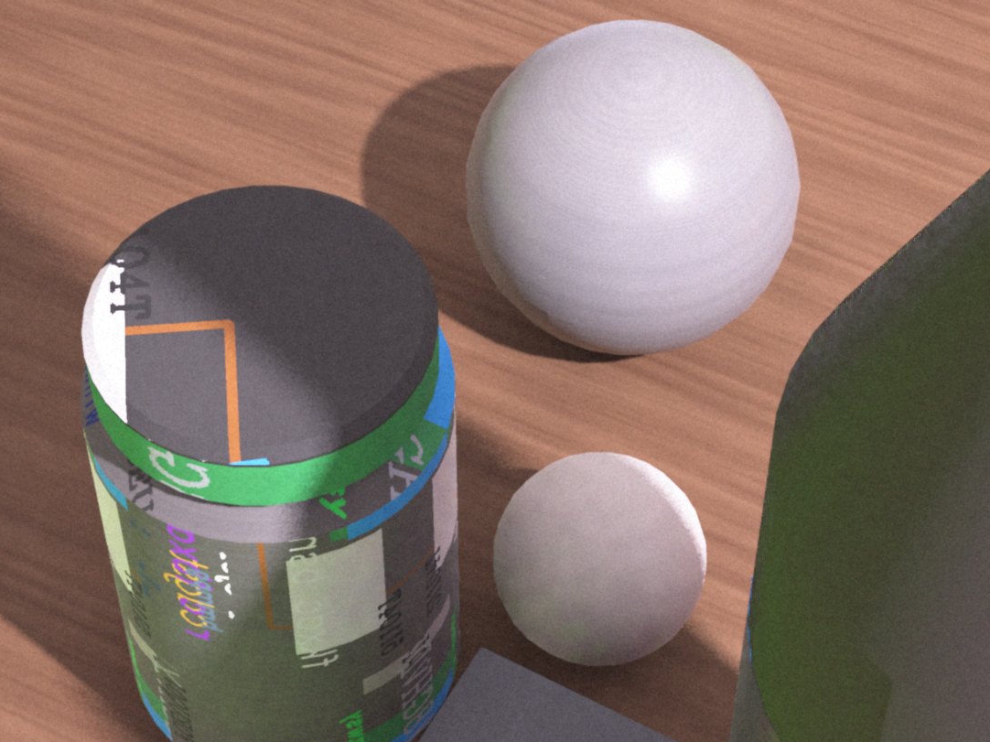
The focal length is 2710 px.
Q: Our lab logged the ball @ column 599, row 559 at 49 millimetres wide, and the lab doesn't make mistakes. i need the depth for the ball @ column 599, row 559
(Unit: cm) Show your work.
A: Actual span ≈ 4.9 cm, as given
Edges: (493, 559), (705, 559)
Apparent span = 705 − 493 = 212 px
Distance = focal length × actual span / apparent span = 2710 × 4.9 / 212 = 62.6 cm
